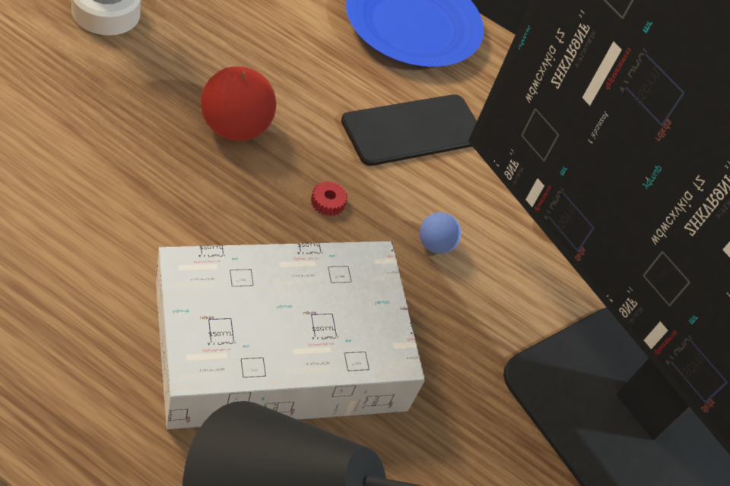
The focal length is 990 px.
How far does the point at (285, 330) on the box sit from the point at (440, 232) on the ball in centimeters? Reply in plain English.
It comes to 21.6 centimetres.
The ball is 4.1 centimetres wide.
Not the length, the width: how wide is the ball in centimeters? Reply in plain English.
4.1 centimetres wide.
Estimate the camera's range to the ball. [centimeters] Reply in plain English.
99.8 centimetres.
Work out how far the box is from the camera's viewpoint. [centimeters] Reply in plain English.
86.4 centimetres.
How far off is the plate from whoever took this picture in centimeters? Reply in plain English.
The depth is 122.6 centimetres.
